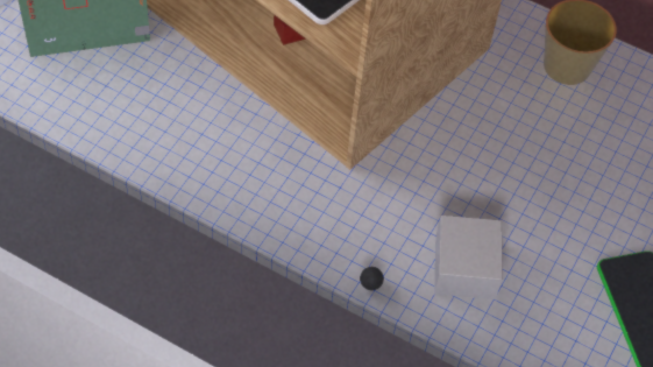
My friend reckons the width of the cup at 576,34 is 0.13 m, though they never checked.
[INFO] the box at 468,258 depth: 1.5 m.
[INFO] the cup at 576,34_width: 0.09 m.
